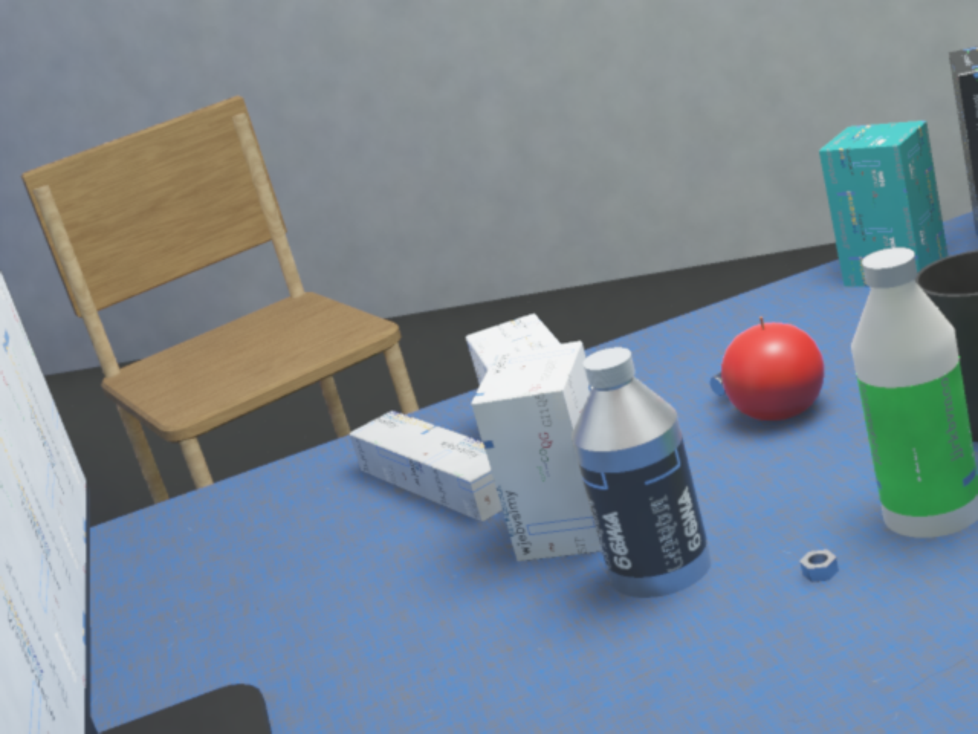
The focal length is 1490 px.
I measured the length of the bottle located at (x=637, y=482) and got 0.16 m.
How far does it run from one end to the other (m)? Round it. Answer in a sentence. The overall length of the bottle located at (x=637, y=482) works out to 0.16 m.
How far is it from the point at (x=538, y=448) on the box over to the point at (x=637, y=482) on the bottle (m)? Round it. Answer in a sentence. The direct distance between the point at (x=538, y=448) on the box and the point at (x=637, y=482) on the bottle works out to 0.1 m.
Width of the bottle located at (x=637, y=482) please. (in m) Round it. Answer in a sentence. The span of the bottle located at (x=637, y=482) from edge to edge is 0.07 m.
